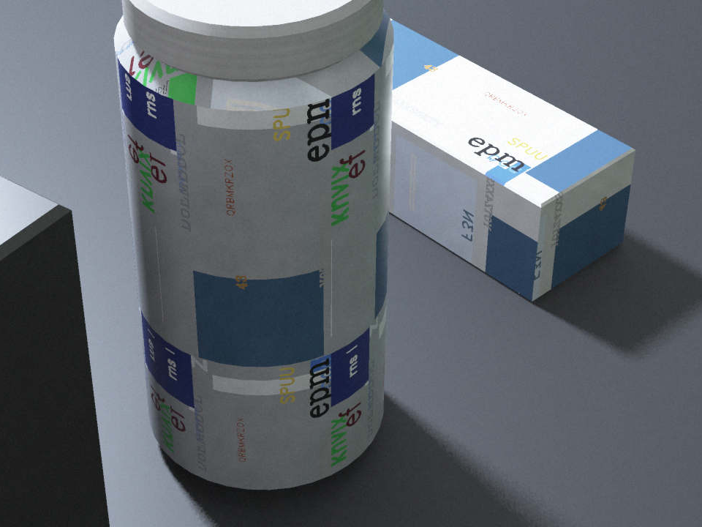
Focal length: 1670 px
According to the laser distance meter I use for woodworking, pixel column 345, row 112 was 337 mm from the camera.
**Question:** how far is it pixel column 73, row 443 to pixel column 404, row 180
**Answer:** 157 mm

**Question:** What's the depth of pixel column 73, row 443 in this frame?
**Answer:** 351 mm

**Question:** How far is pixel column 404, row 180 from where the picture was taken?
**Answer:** 476 mm

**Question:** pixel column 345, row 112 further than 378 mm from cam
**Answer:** Nope

